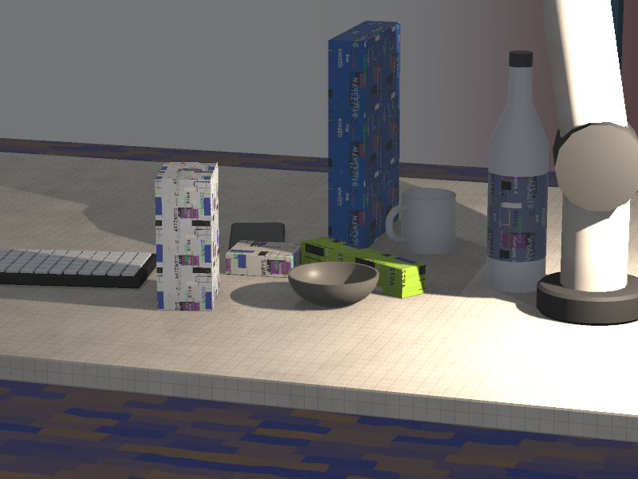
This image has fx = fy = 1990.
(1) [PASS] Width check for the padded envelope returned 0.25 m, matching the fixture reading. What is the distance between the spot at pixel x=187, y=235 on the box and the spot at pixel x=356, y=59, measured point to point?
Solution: About 0.4 m.
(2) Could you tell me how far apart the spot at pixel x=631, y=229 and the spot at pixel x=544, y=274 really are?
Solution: About 0.35 m.
